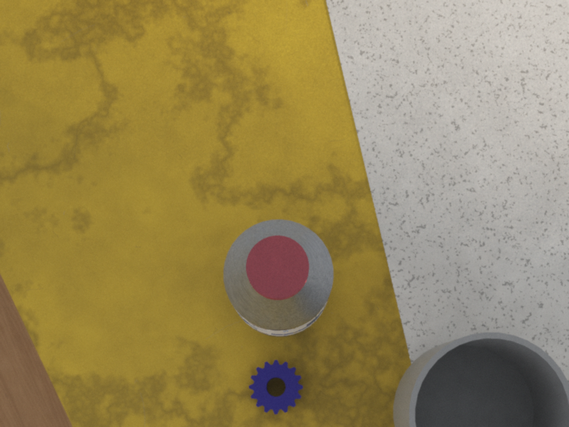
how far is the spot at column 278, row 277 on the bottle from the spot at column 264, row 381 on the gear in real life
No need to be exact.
13 cm

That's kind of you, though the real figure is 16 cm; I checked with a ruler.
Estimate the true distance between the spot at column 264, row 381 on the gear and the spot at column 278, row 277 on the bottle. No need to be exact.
I'll go with the given 16 cm.

